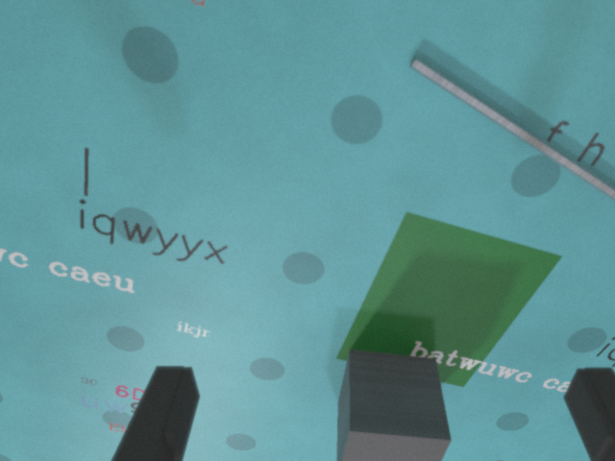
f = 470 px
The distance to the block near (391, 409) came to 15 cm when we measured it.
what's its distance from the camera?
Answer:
15 cm
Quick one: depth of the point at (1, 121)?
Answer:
12.7 cm
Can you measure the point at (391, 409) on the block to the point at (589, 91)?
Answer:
10.8 cm
